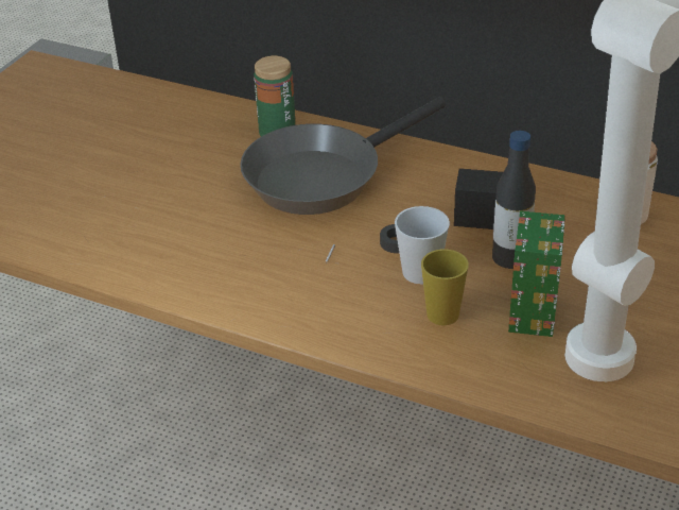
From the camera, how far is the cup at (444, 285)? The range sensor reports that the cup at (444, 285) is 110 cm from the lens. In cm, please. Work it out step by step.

Distance = 110.0 cm (your figure)
So the depth is 110.0 cm.
